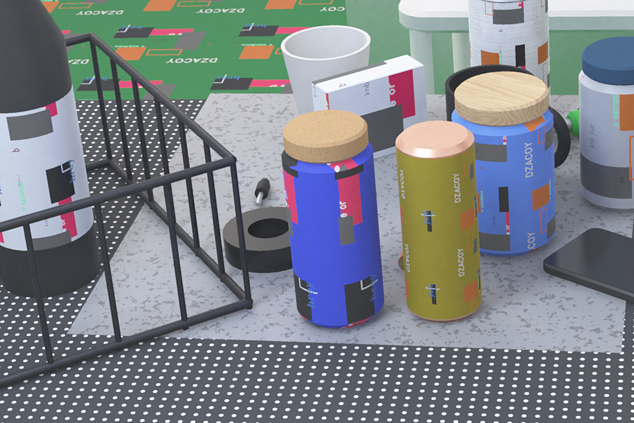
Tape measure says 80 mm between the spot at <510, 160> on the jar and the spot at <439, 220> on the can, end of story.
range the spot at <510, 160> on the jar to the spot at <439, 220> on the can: 80 mm
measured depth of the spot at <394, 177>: 1147 mm
